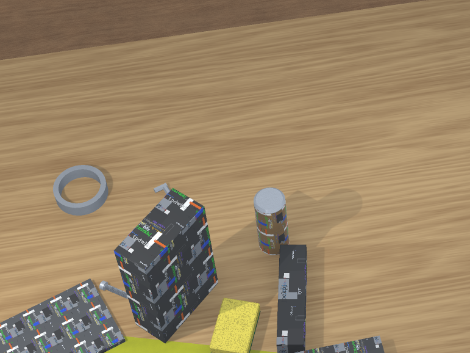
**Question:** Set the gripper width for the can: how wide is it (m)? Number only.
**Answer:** 0.05

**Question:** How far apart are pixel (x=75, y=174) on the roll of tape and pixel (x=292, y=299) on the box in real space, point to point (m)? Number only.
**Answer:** 0.49

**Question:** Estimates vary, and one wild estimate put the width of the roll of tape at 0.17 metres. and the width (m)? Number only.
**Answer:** 0.09

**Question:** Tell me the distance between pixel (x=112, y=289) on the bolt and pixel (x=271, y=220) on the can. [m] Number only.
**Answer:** 0.3

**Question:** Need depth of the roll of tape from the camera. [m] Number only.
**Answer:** 2.23

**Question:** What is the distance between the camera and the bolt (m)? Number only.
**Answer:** 2.08

